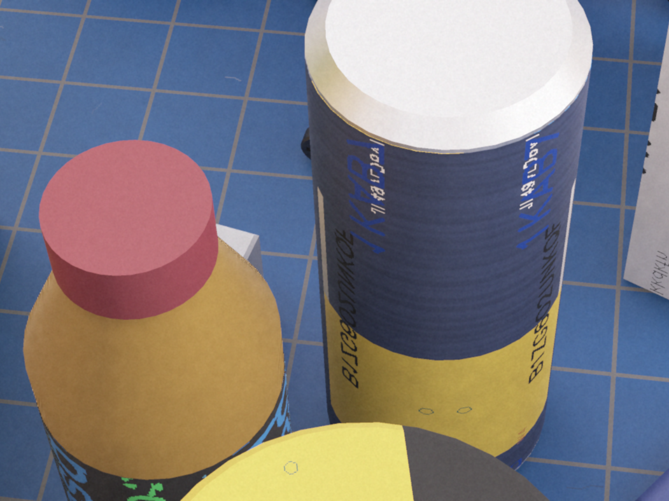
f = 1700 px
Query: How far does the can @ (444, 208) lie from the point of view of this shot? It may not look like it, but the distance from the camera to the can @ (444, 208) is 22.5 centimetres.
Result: 22.5 centimetres.
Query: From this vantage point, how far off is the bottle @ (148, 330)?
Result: 21.7 centimetres.
